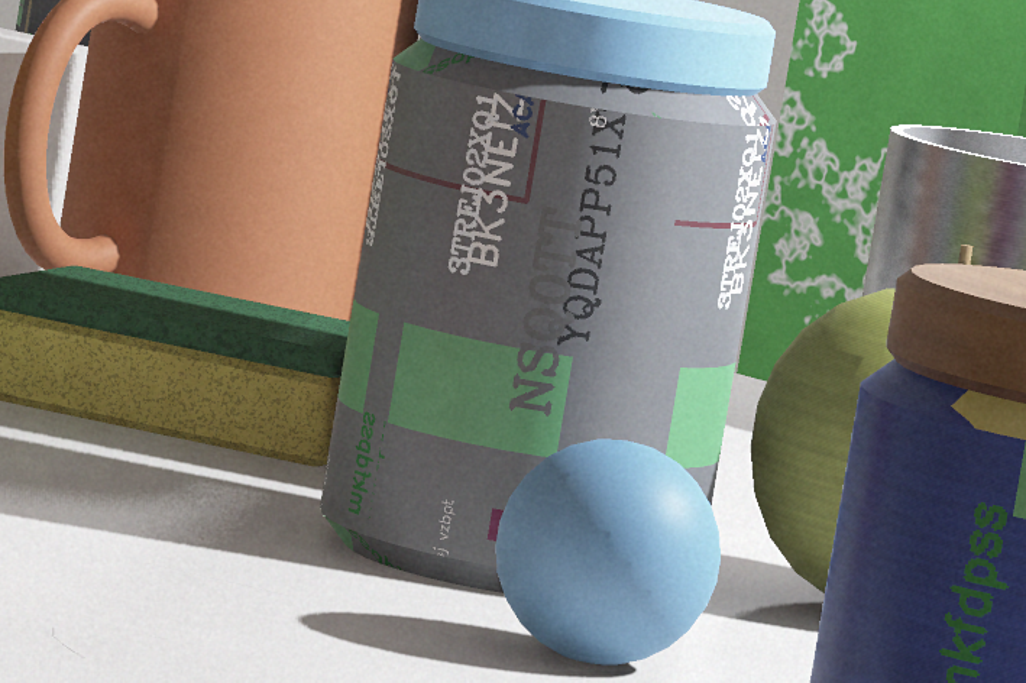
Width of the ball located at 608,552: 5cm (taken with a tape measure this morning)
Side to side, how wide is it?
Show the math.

True span ≈ 5.0 cm (given)
There's nothing to calculate: the width is 5.0 cm.
